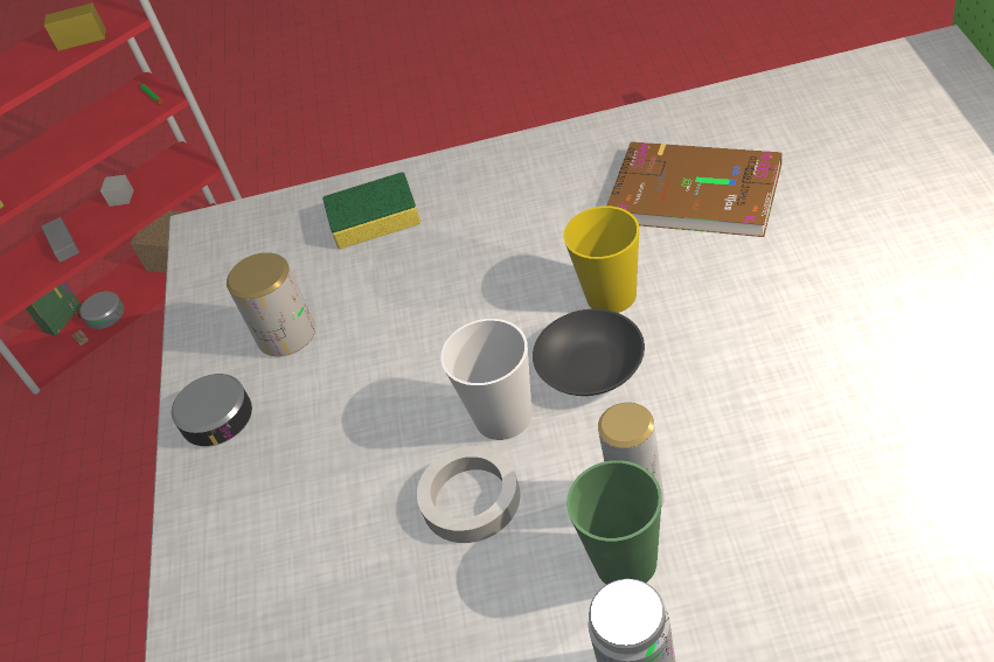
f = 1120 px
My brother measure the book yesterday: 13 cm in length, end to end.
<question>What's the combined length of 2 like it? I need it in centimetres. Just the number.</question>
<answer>26</answer>
